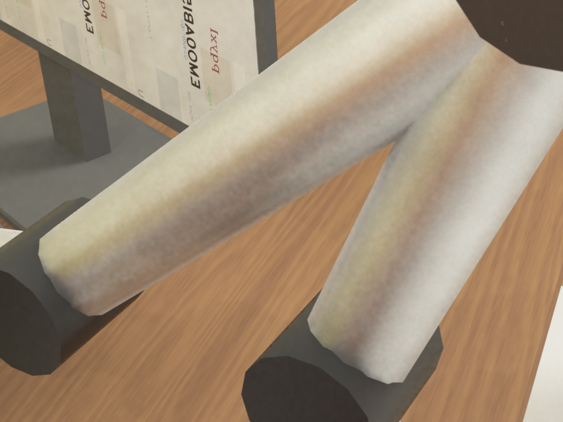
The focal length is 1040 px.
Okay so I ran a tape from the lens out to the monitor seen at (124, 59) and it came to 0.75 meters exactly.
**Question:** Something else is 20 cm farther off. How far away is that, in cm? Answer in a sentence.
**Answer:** It works out to 95 cm.

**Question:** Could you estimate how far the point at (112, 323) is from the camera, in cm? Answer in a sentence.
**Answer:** That's 72.1 cm.

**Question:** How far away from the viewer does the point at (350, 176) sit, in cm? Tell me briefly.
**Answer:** 87.5 cm from the camera.

